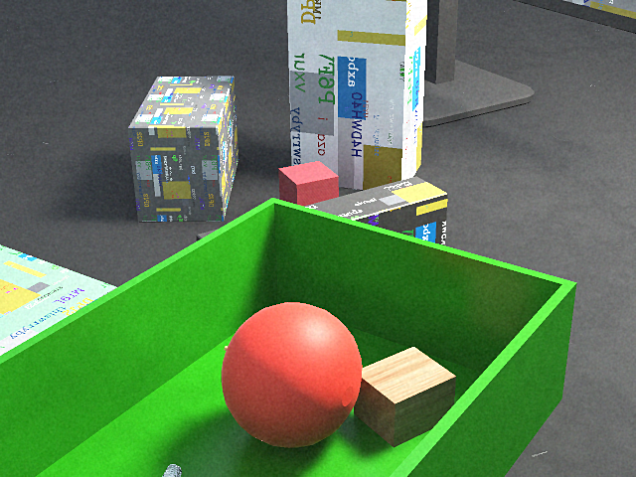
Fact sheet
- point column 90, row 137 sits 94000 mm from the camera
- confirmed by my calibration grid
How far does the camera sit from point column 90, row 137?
I think there's been a mix-up: it looks like 909 mm, not 94000 mm.
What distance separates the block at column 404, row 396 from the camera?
about 482 mm
